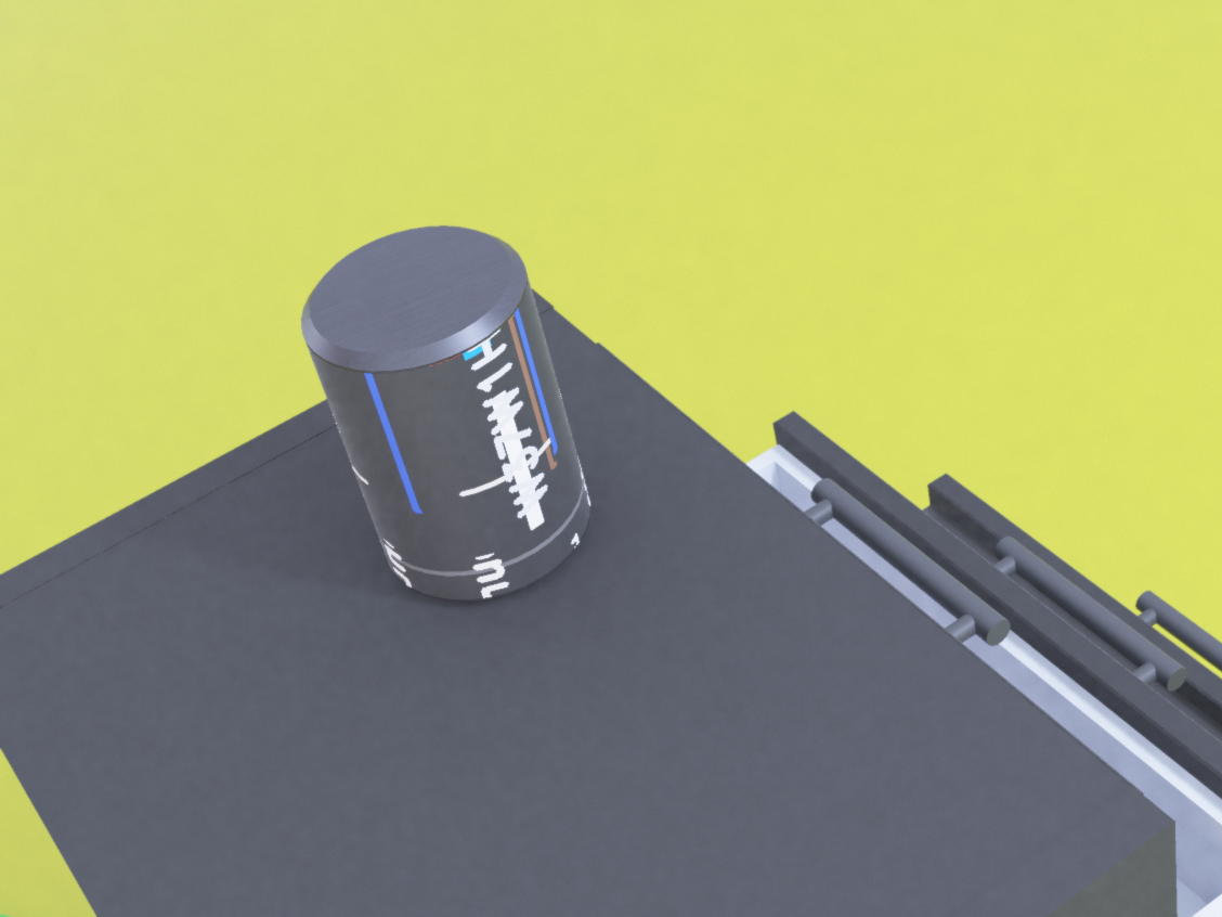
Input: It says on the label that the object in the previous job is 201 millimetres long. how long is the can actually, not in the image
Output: Roughly 126 millimetres at its longest.
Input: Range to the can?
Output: It's roughly 638 millimetres from the lens.
